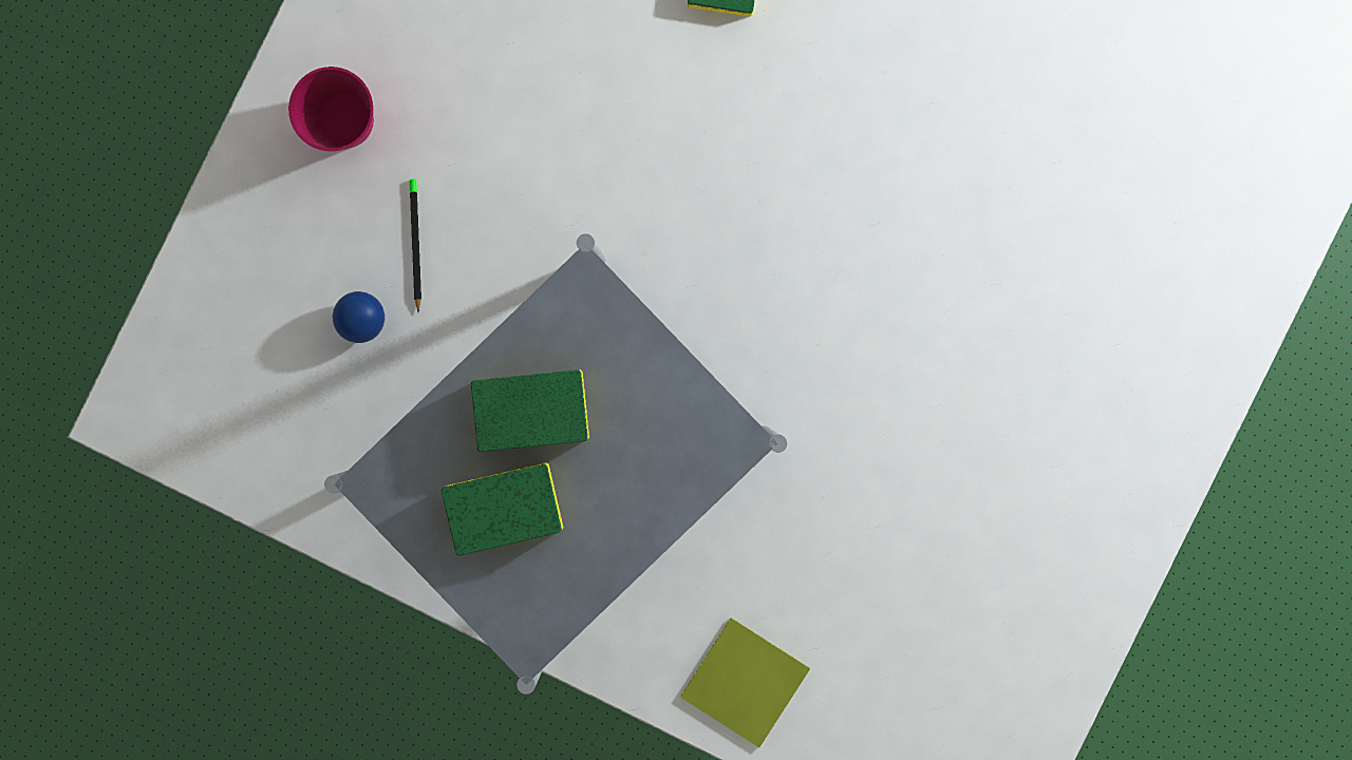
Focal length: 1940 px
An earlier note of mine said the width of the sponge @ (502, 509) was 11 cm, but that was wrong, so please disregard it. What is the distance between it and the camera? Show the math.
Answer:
True size ≈ 6.7 cm
Edge pixels: (494, 474), (510, 543)
Apparent size = √((510 − 494)² + (543 − 474)²) = 71 px
Depth = focal length × true size / apparent size = 1940 × 6.7 / 71 = 183.1 cm
